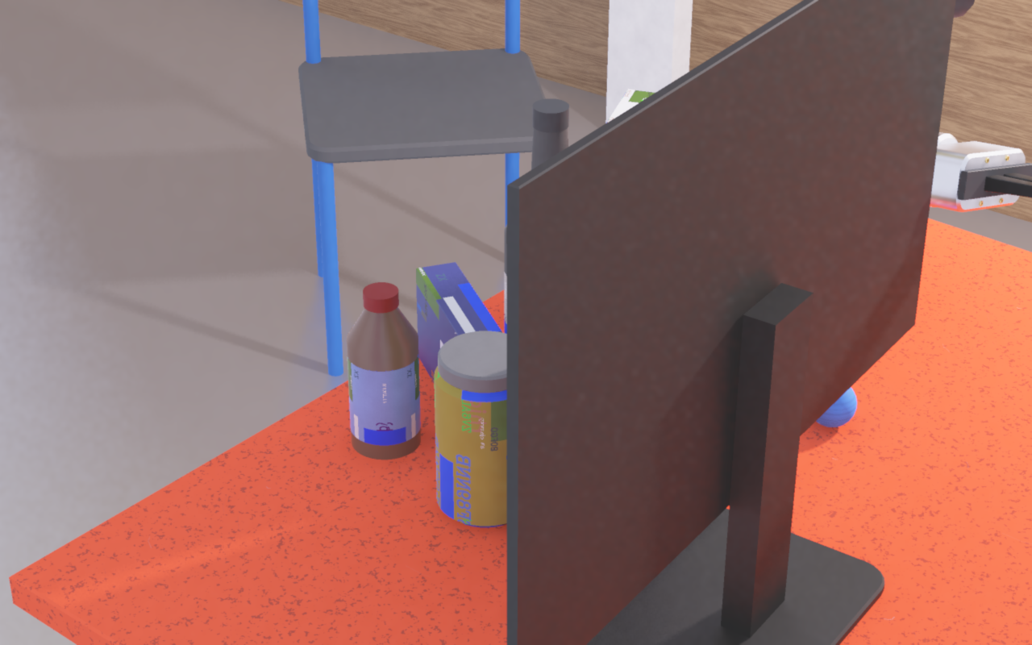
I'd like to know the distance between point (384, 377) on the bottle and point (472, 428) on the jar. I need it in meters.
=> about 0.13 meters
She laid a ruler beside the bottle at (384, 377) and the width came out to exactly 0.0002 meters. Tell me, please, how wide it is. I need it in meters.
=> I think there's been a mix-up: it looks like 0.06 meters, not 0.0002 meters.
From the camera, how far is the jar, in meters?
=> about 1.5 meters
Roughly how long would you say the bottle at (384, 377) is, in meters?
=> about 0.16 meters
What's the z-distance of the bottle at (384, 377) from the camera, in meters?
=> about 1.6 meters
